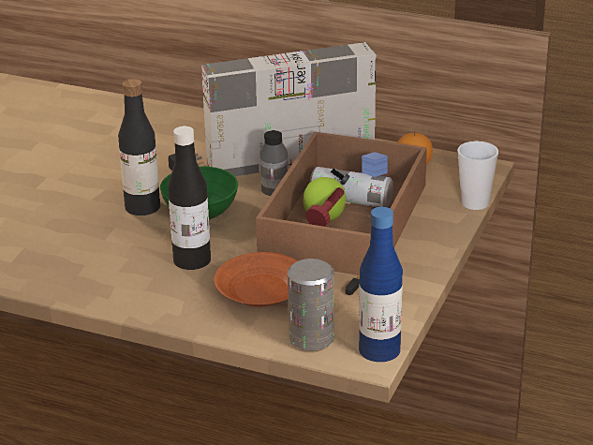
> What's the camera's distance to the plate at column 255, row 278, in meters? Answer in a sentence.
The plate at column 255, row 278 sits about 2.19 meters away.
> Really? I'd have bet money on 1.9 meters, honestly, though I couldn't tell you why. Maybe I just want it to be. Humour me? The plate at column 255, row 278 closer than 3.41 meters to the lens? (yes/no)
Yes.
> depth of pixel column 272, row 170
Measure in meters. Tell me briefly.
Depth: 2.39 meters.
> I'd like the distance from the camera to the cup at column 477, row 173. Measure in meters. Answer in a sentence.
I'd estimate 2.32 meters.
